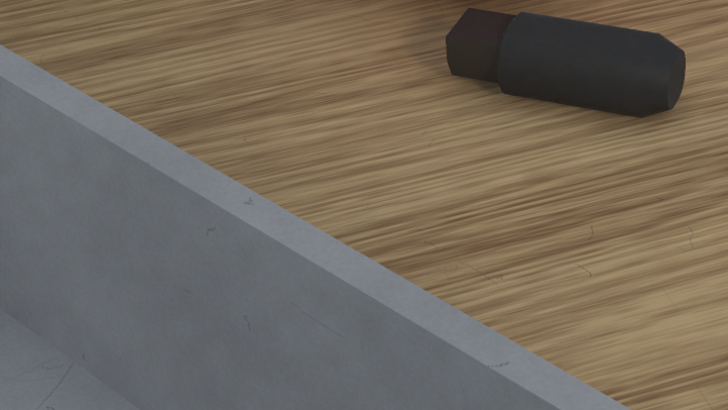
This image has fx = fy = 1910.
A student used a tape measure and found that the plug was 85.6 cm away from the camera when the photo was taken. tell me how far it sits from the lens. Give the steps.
Depth = 85.6 cm (given)
There's nothing to calculate: the depth is 85.6 cm.
